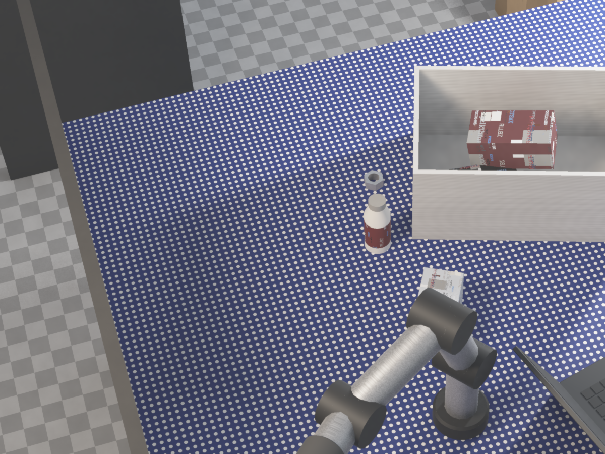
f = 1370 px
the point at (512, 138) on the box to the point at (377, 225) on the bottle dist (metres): 0.28
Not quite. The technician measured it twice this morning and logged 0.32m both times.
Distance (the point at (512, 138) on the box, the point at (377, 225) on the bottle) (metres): 0.32
